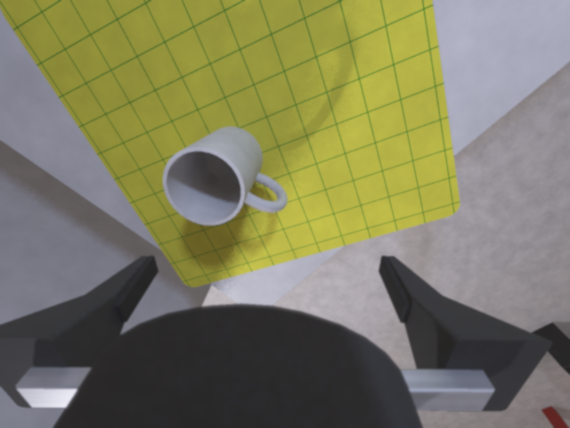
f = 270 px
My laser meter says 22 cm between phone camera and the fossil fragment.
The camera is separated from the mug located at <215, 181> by 30 cm.
